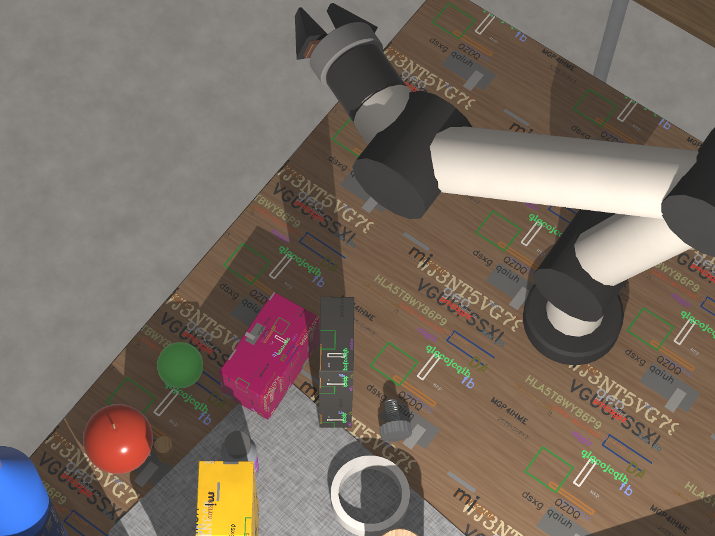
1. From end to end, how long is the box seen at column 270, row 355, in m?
0.14
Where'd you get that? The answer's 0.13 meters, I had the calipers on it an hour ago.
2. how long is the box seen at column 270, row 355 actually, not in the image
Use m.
0.13
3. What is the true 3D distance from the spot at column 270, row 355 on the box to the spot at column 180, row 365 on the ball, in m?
0.1
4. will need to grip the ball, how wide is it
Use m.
0.05
